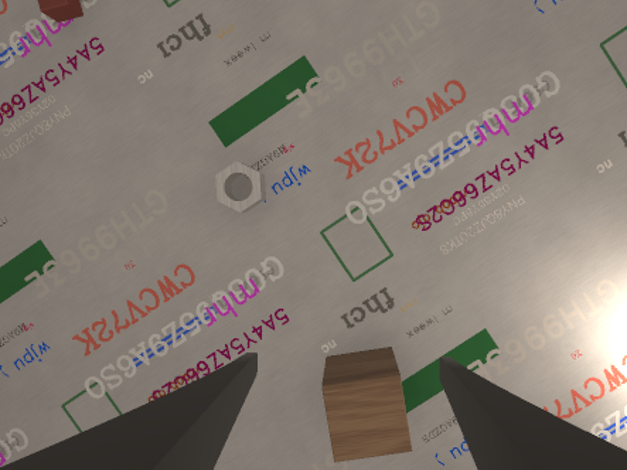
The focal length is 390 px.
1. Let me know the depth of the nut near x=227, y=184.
34.7 centimetres.
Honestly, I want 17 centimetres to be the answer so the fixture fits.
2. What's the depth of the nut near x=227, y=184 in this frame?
34.7 centimetres.
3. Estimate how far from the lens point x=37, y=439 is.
39.5 centimetres.
